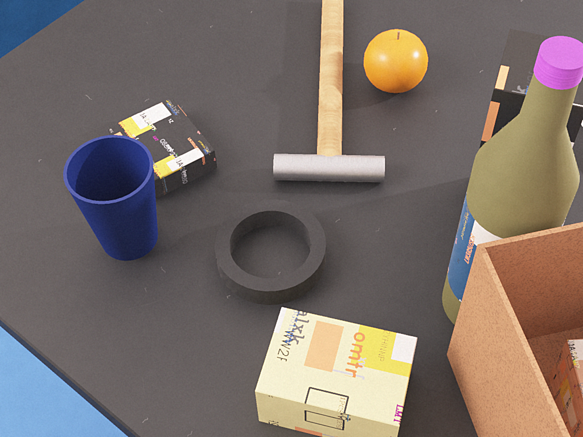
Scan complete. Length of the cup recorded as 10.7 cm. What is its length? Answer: 10.7 cm
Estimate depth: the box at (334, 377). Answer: Approx. 59.2 cm
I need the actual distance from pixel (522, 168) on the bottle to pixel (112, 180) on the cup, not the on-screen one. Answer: Approx. 35.3 cm
